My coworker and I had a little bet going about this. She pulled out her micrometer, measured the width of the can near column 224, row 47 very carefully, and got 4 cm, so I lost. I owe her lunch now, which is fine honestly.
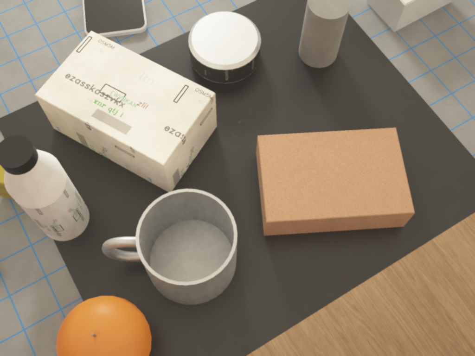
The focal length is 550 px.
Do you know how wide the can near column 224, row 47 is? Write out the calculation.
Actual size = 4.0 cm (from the question)
Answer: 4.0 cm
